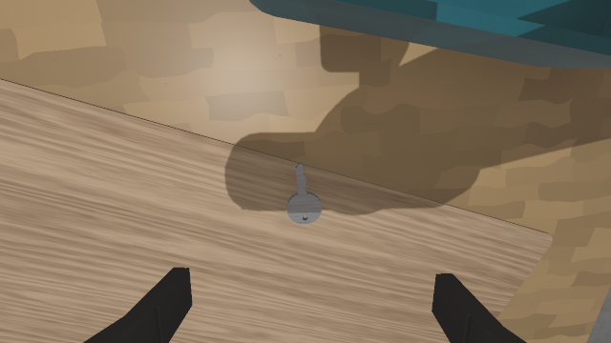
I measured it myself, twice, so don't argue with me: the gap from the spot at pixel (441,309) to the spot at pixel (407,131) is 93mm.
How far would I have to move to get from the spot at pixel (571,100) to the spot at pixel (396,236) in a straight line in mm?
Roughly 120 millimeters
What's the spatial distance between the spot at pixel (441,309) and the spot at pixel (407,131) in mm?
93 millimeters
